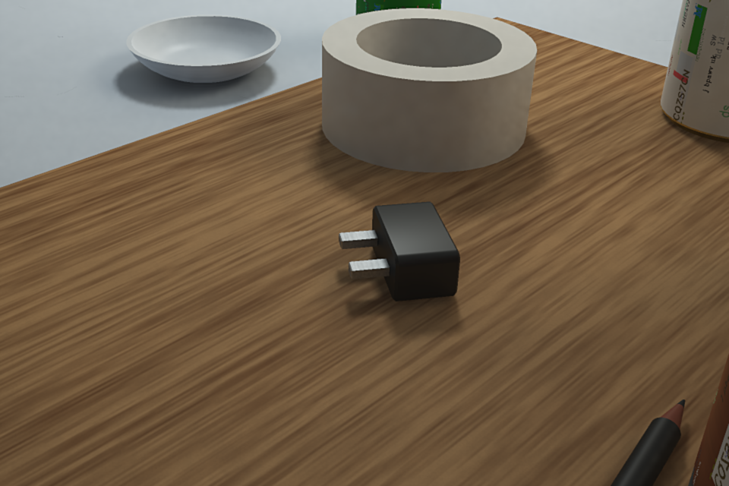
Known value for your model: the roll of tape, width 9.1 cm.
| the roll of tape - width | 9.1 cm |
